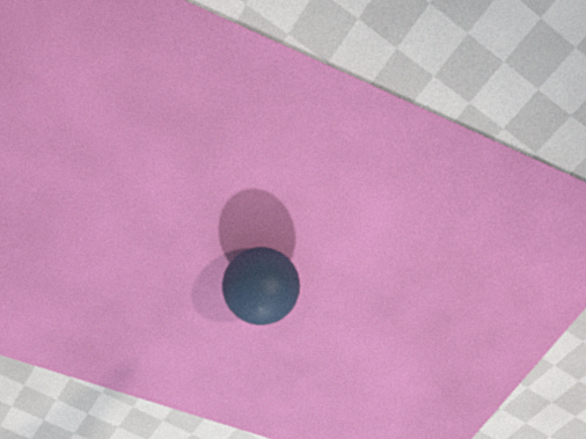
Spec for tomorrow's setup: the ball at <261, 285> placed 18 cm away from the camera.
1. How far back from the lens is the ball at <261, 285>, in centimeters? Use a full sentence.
Measured from the camera, the ball at <261, 285> is 22.3 cm away.
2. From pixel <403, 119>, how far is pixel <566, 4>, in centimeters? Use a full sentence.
Between pixel <403, 119> and pixel <566, 4>, the distance is 7.4 cm.
